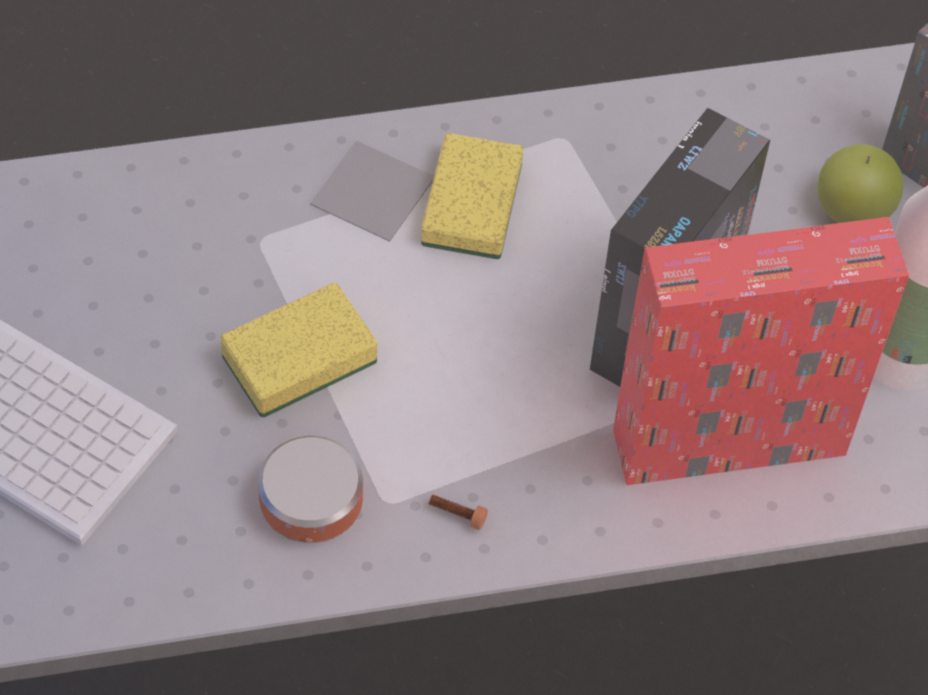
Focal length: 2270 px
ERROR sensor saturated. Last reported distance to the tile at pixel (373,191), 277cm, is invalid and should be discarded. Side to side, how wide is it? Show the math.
Depth ≈ 203.1 cm
Endpoints: (332, 172), (411, 209)
Span in the image = √((411 − 332)² + (209 − 172)²) = 87 px
Real span = depth × span in the image / focal length = 203.1 × 87 / 2270 = 7.8 cm
